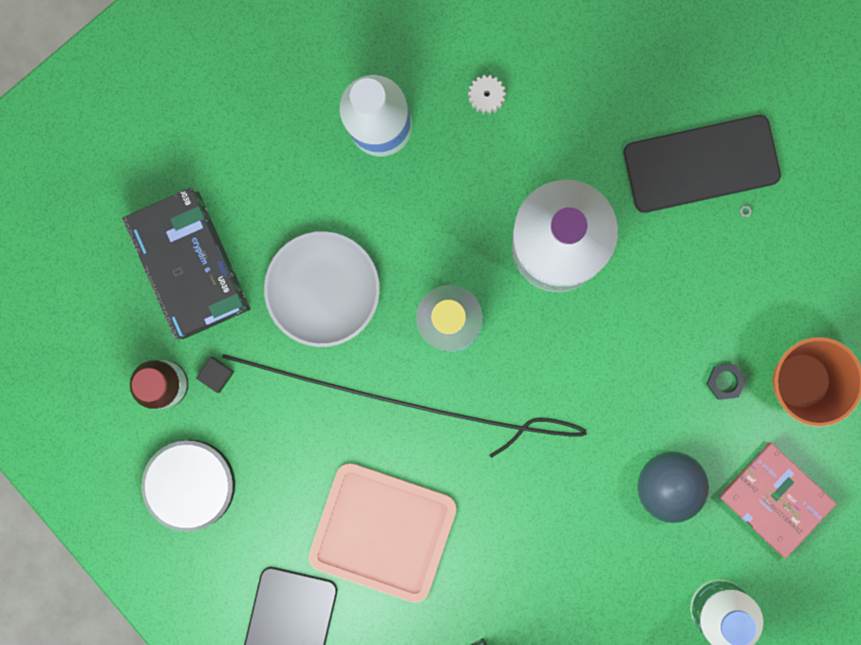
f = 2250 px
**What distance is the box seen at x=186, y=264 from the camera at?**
2.08 metres.

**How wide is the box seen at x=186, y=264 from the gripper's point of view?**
0.07 metres.

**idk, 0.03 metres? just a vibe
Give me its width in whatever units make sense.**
0.07 metres.

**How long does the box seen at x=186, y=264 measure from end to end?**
0.13 metres.

